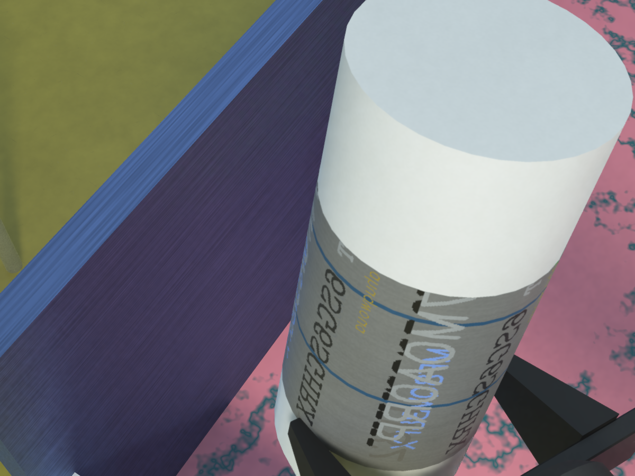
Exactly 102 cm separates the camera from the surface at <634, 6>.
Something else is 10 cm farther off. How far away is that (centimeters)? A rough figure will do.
Going by the figure you gave, it's 112 cm.
